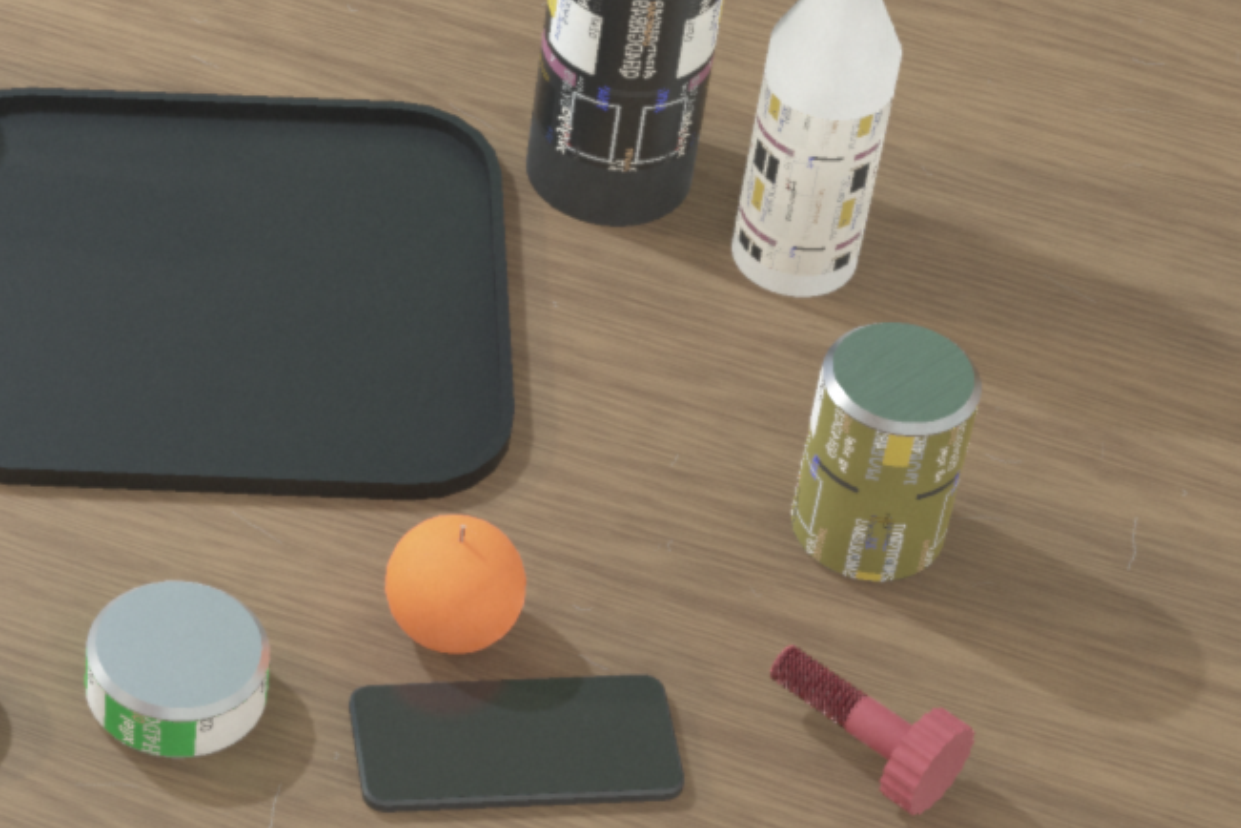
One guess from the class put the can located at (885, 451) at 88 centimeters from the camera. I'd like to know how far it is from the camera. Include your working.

Physical span ~ 12.4 cm
Endpoints: (852, 576), (915, 326)
Span in pixels = sqrt((915 - 852)**2 + (576 - 326)**2) = 258 px
Focal length ~ 4170 px
Distance = focal length * physical span / span in pixels = 4170 * 12.4 / 258 = 200.4 cm
